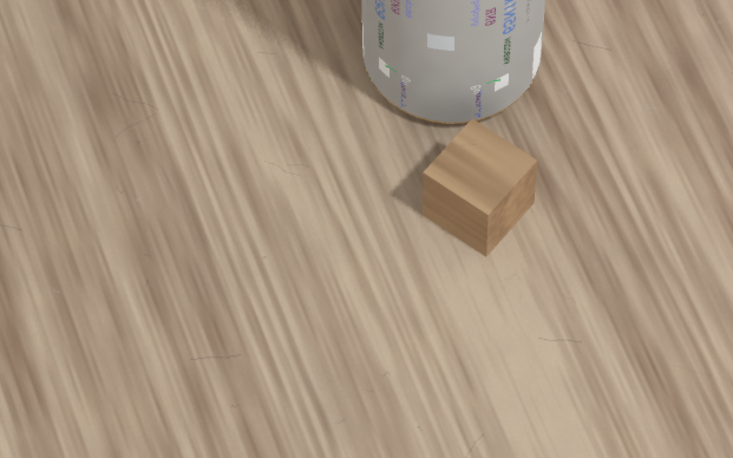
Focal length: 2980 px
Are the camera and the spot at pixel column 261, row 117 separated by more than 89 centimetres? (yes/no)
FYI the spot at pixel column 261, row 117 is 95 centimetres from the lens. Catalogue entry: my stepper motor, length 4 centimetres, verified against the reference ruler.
yes
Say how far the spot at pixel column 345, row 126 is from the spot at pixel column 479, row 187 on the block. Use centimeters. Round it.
6 centimetres
